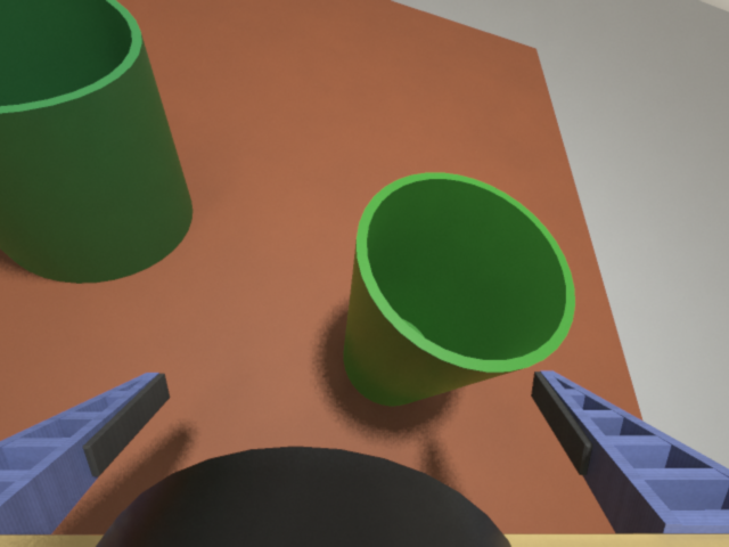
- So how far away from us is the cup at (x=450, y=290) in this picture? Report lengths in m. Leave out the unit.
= 0.164
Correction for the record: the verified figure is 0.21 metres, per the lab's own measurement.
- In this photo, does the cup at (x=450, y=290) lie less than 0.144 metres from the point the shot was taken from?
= No.
